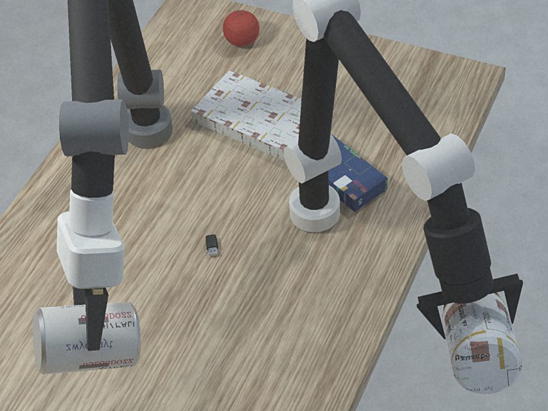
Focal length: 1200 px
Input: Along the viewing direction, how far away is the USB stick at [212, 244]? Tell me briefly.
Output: 172 cm, roughly.
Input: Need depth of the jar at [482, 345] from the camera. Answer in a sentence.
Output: It's about 138 cm away.
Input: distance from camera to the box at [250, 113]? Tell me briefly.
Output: Maybe 187 cm.
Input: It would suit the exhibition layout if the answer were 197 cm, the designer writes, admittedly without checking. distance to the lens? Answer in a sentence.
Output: It's roughly 187 cm from the lens.
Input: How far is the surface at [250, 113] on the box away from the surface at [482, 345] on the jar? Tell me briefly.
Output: Roughly 64 cm in a straight line.
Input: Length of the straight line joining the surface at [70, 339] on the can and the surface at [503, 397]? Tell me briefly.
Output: Estimated: 150 cm.
